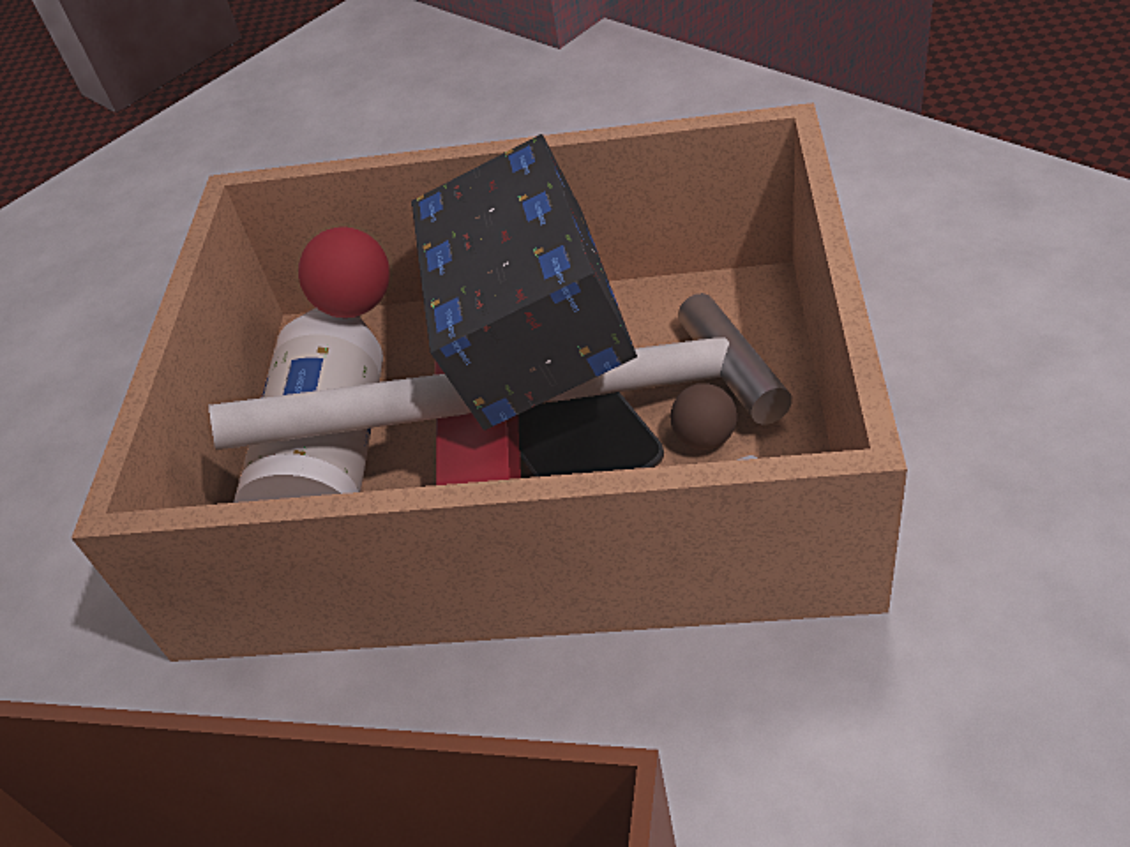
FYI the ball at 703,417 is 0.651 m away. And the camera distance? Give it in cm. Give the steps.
Distance from the camera ≈ 65.1 cm (from the question)
So the depth is 65.1 cm.
